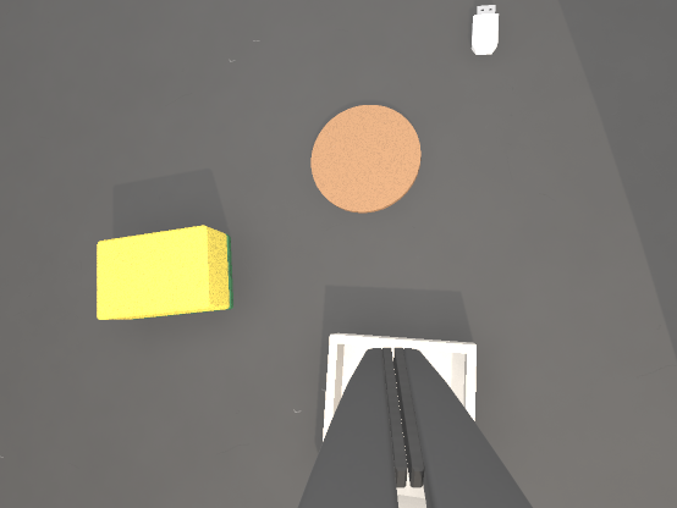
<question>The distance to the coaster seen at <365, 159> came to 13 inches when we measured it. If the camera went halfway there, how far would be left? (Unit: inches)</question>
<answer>6.5</answer>
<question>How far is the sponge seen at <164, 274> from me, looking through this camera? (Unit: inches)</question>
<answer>12.6</answer>
